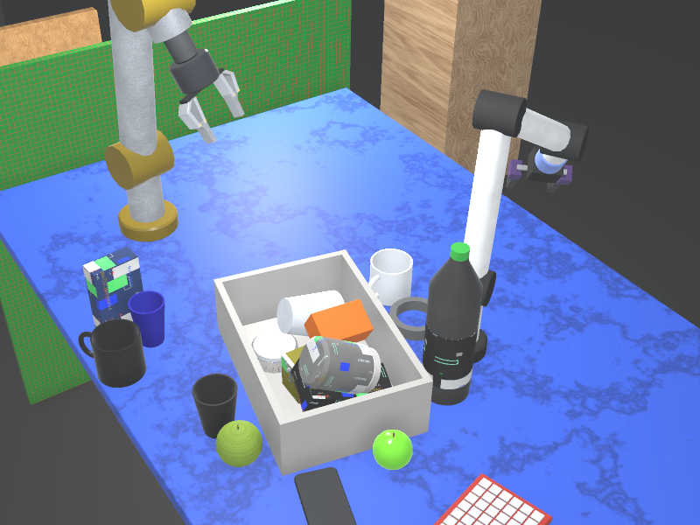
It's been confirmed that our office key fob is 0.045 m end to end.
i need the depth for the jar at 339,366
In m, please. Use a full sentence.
The jar at 339,366 sits 1.43 m from the camera.

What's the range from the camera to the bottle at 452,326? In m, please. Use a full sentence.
The depth at the bottle at 452,326 is 1.48 m.

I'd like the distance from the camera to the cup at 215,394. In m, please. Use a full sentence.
Seen from the camera, the cup at 215,394 lies at a depth of 1.54 m.

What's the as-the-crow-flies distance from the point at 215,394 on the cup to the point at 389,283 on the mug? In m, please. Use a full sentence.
The segment joining the point at 215,394 on the cup and the point at 389,283 on the mug has a length of 0.42 m.

